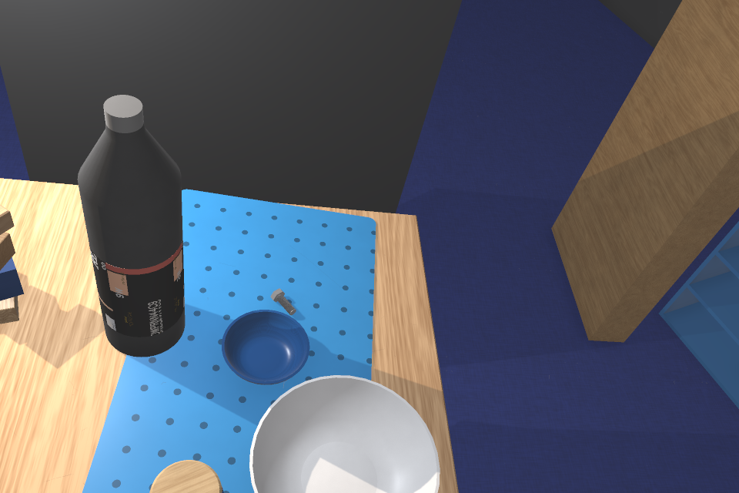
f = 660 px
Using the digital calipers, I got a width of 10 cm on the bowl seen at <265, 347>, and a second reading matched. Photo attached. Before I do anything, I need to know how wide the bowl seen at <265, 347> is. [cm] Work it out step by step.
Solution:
True span ≈ 10.0 cm (from the question)
So the width is 10.0 cm.
